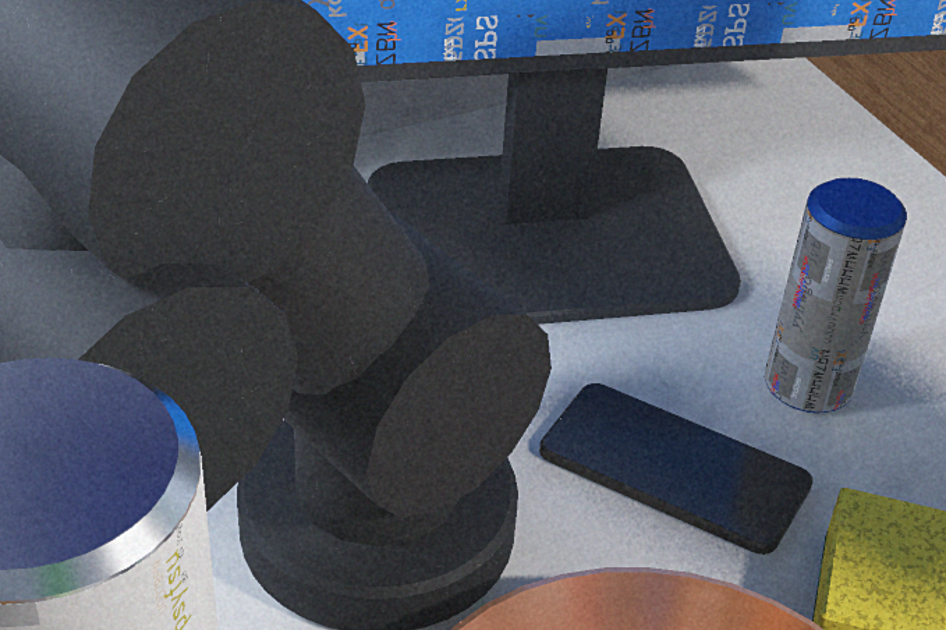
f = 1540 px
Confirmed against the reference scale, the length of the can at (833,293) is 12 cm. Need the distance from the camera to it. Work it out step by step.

True size = 12.0 cm (as stated)
Endpoints: (799, 410), (865, 181)
Size in pixels = sqrt((865 - 799)^2 + (410 - 181)^2) = 238 px
Depth = focal length * true size / size in pixels = 1540 * 12.0 / 238 = 77.6 cm
